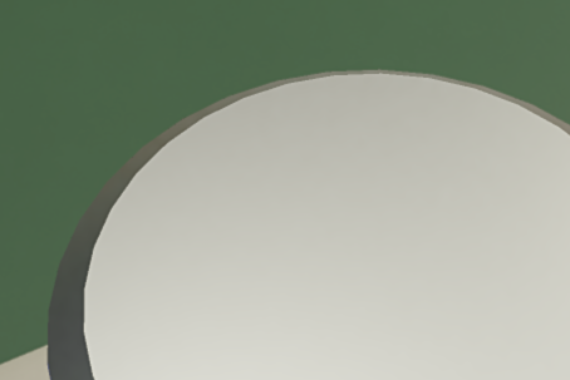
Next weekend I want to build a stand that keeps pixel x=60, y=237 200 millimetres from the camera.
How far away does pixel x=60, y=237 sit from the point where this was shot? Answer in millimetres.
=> approx. 345 millimetres
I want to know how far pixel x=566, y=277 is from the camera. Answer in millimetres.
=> approx. 191 millimetres
